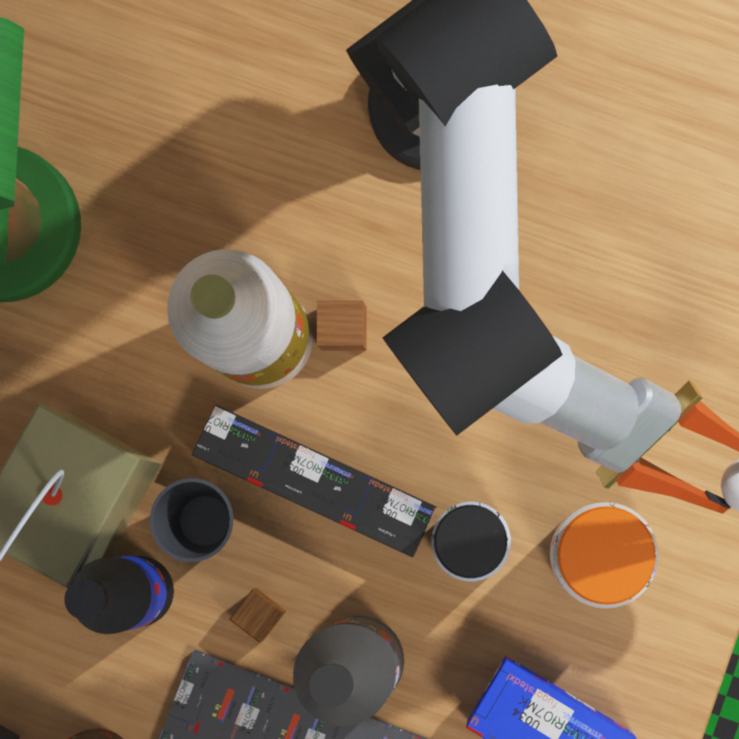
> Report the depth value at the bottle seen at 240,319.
150 cm
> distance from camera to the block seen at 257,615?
173 cm
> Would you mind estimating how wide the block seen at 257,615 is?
3 cm
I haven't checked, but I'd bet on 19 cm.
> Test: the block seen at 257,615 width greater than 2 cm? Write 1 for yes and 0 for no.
1
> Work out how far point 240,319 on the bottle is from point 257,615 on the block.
33 cm
